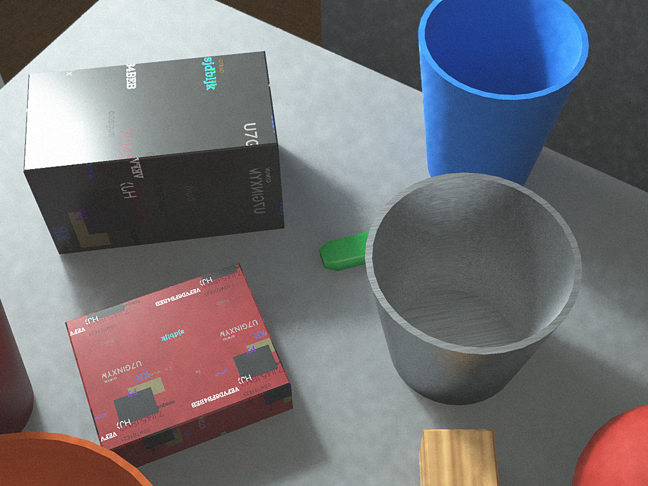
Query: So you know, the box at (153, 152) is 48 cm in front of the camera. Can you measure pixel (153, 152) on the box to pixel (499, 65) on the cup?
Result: 20.5 cm
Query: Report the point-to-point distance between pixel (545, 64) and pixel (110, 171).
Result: 24.2 cm
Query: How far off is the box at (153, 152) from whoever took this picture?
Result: 48 cm
